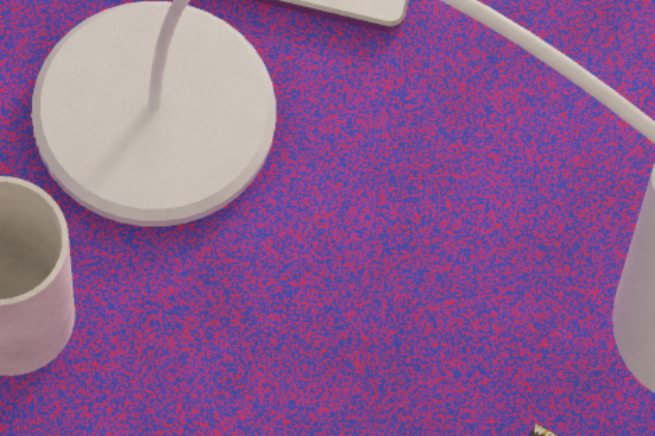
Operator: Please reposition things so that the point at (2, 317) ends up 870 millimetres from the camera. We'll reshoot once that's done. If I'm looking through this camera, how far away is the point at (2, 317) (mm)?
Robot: 1071
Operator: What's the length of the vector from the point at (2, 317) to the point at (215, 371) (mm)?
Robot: 142
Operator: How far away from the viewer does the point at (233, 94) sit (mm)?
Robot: 1210
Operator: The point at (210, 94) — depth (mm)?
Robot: 1209
